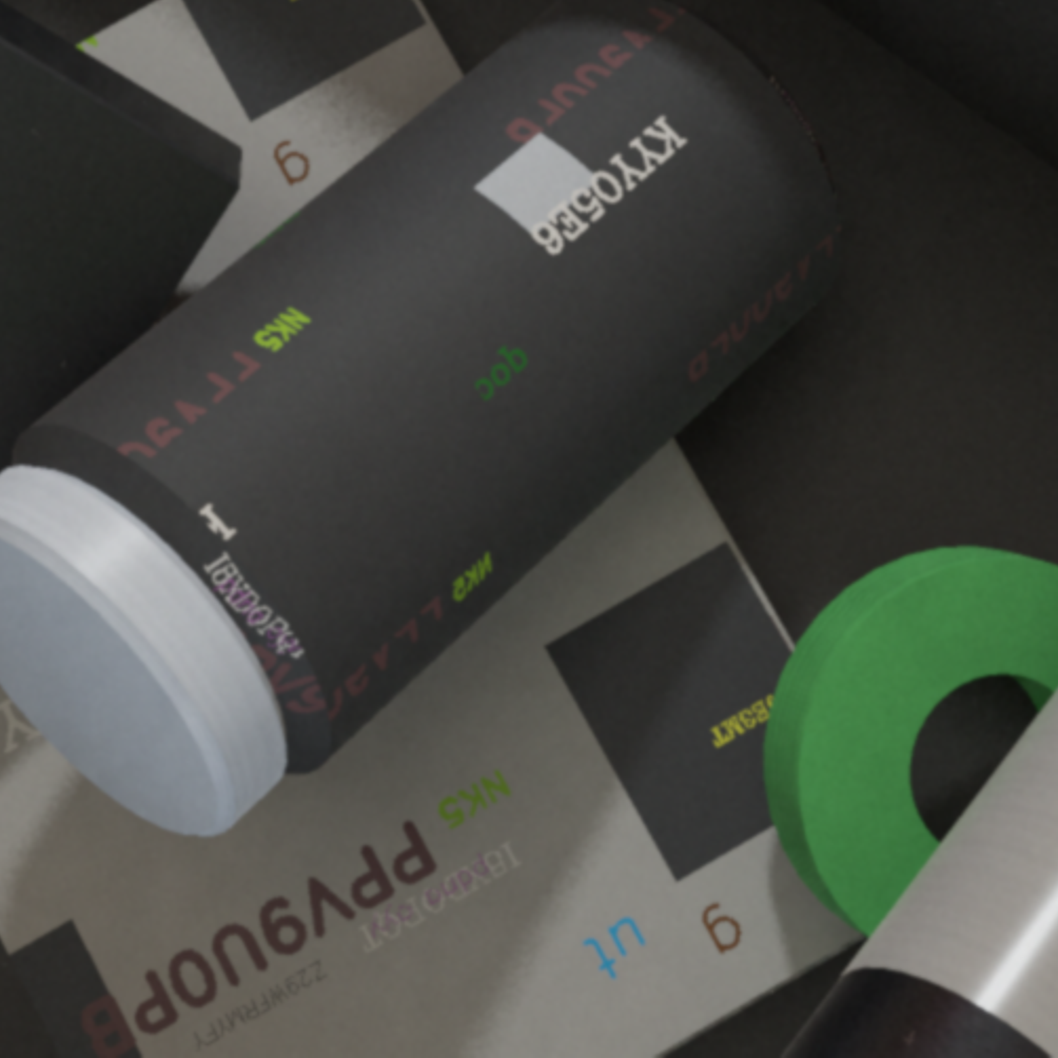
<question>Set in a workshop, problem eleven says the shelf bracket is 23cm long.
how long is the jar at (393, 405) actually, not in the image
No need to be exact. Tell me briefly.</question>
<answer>That's around 16cm.</answer>
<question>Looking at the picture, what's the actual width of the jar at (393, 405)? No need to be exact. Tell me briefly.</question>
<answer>Around 7cm across.</answer>
